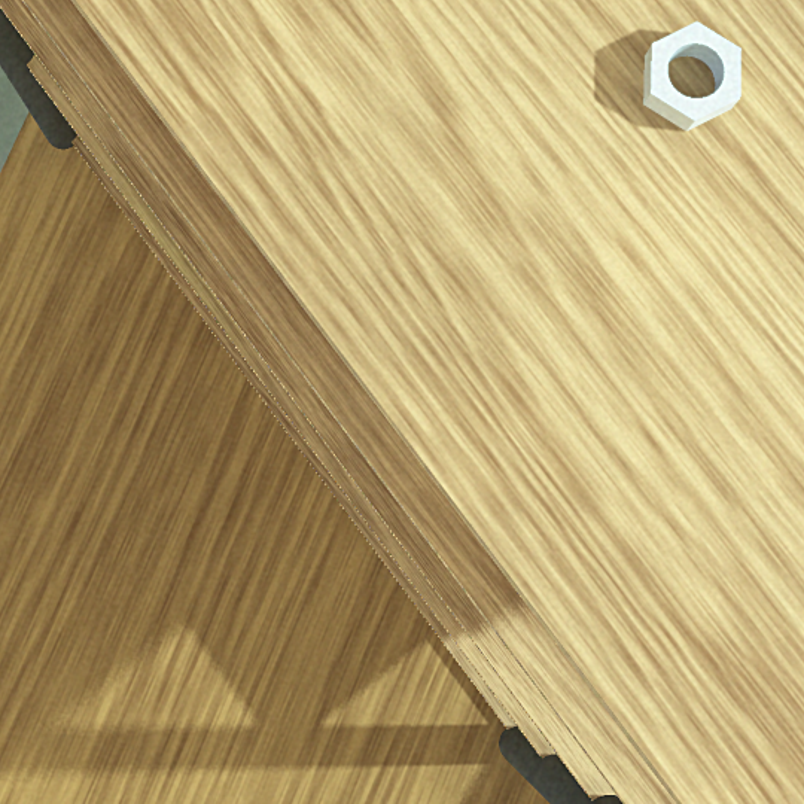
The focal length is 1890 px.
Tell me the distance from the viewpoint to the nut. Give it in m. Looks like 0.343 metres.
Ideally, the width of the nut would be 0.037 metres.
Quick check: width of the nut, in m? Approximately 0.018 metres.
